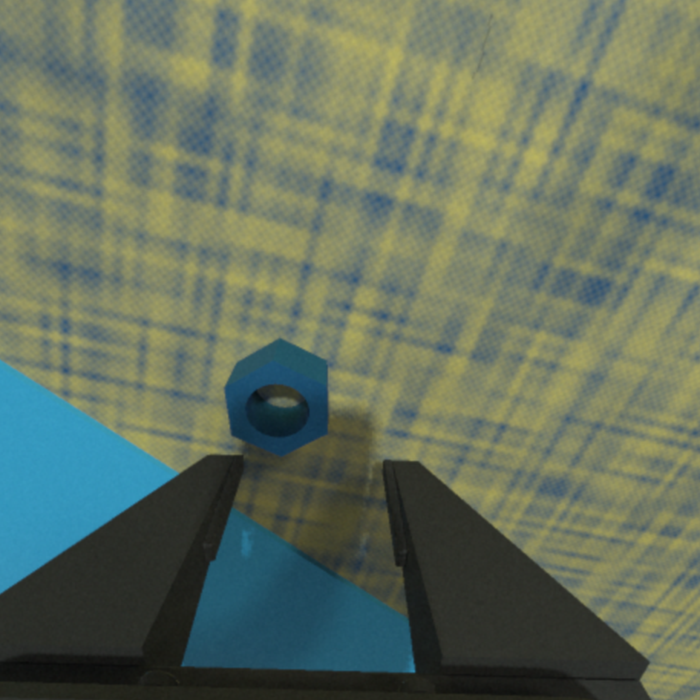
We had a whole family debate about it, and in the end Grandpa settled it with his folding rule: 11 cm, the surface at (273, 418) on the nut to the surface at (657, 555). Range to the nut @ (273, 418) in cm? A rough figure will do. 8 cm
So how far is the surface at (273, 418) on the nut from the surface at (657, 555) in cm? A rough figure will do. 11 cm
